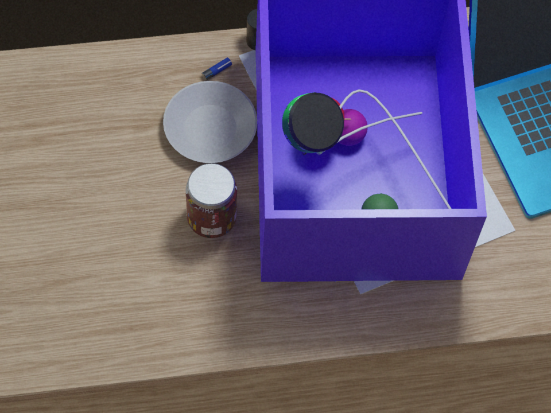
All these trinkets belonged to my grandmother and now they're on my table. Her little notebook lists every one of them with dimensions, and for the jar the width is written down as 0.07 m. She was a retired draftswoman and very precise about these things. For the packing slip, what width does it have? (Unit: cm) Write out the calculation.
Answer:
Actual size = 7.0 cm (as stated)
There's nothing to calculate: the width is 7.0 cm.
